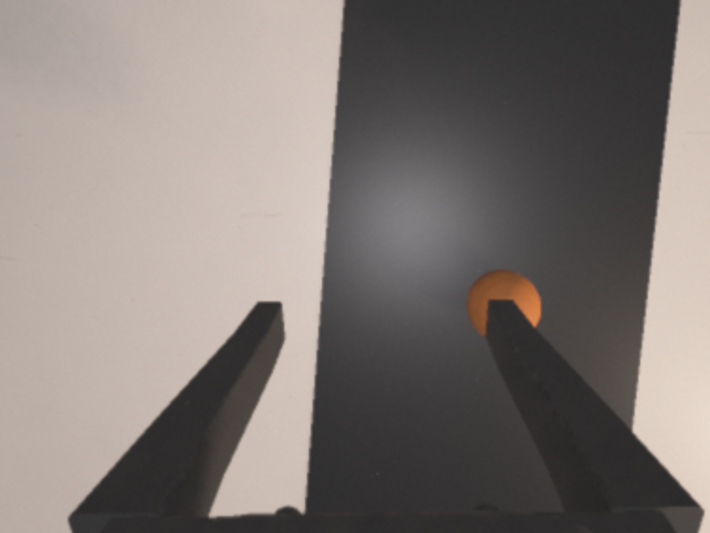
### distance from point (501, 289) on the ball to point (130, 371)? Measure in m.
Approximately 0.241 m

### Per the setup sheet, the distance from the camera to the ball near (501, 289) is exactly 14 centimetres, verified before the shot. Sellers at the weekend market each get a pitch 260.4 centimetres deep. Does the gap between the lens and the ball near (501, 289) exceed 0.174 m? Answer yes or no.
No

